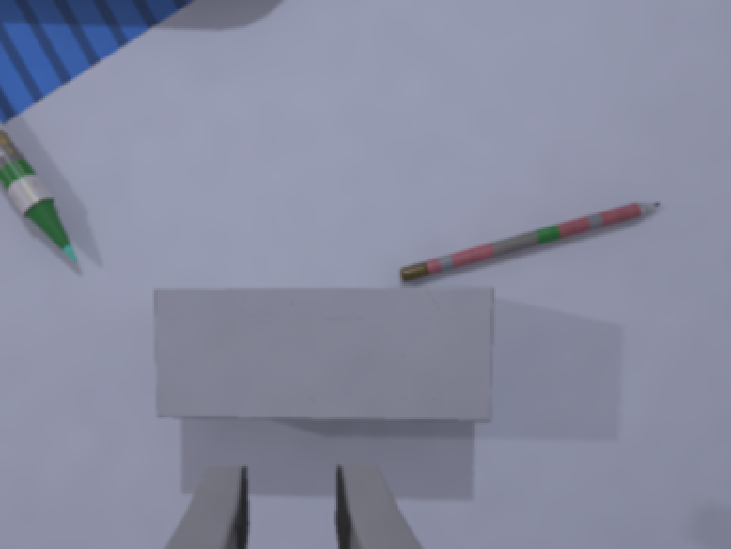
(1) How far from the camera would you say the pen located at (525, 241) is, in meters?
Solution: 0.286 metres
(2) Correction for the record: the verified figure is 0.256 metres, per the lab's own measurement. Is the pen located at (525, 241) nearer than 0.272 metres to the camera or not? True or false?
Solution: True
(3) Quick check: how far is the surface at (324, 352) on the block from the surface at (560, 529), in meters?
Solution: 0.142 metres
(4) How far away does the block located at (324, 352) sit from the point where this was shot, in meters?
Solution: 0.203 metres
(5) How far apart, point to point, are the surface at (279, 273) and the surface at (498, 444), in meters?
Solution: 0.123 metres
